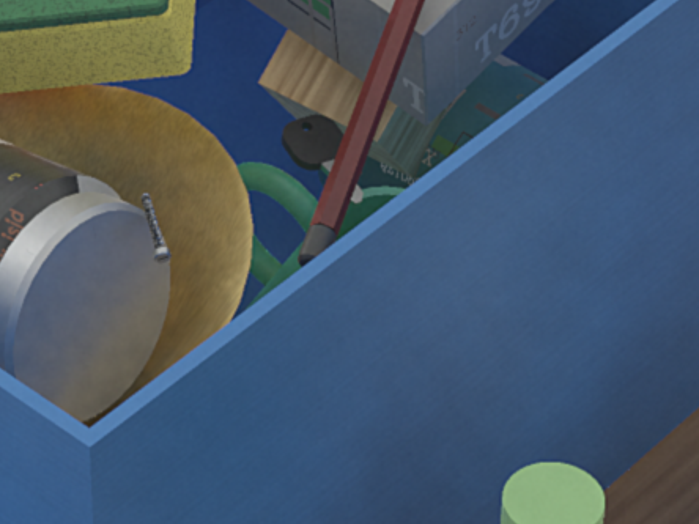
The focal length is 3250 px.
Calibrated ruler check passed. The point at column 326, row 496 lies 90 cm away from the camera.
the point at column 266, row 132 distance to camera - 117 cm
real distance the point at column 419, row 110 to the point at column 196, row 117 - 18 cm
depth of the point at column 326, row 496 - 90 cm
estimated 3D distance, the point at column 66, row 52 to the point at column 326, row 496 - 16 cm
